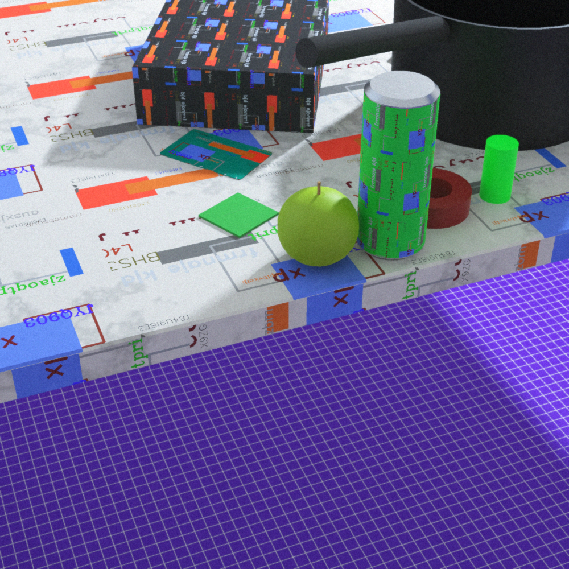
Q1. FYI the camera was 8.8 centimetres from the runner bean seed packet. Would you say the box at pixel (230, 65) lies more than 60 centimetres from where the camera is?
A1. Yes.

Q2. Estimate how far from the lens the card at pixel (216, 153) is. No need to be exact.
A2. 91 centimetres.

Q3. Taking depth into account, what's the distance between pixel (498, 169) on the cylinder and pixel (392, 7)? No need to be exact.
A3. 43 centimetres.

